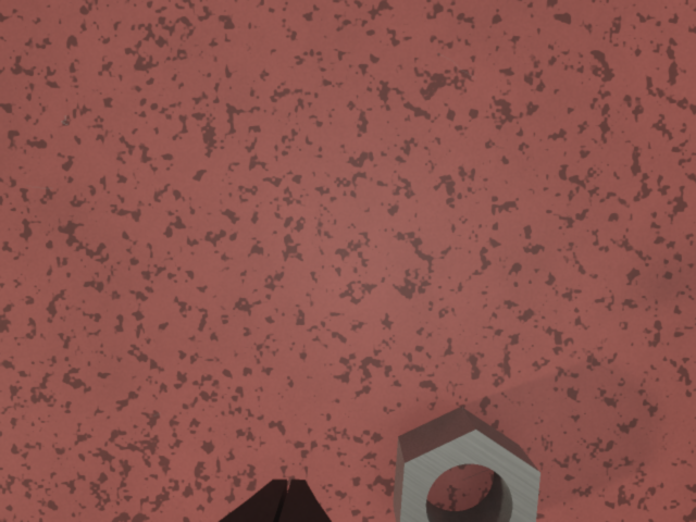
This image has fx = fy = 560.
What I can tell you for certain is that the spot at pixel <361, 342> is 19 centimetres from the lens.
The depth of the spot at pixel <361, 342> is 19 centimetres.
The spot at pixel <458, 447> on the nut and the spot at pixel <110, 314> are 12.2 centimetres apart.
